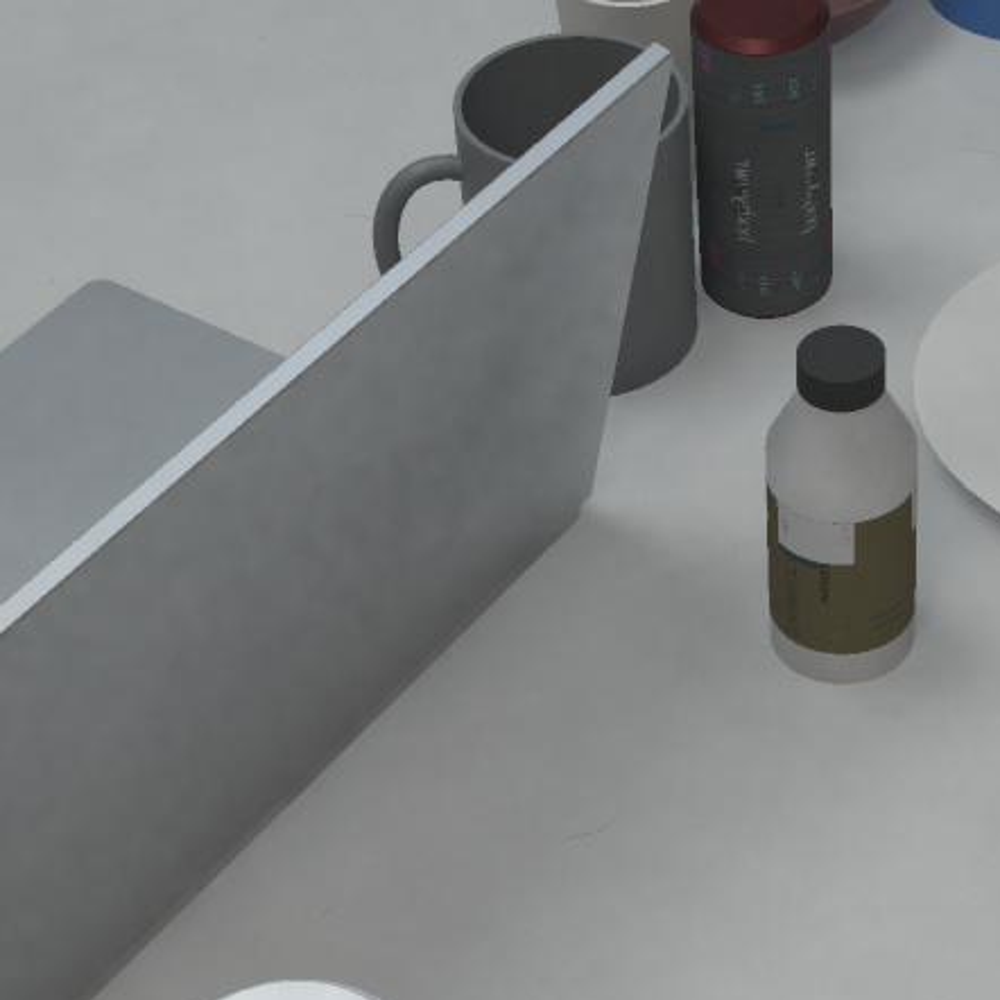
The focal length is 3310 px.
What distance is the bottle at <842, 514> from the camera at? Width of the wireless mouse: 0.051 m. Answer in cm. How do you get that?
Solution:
Actual size ≈ 5.0 cm
Edges: (768, 504), (915, 504)
Size in pixels = 915 - 768 = 147 px
Distance from the camera = focal length · actual size / size in pixels = 3310 · 5.0 / 147 = 112.6 cm
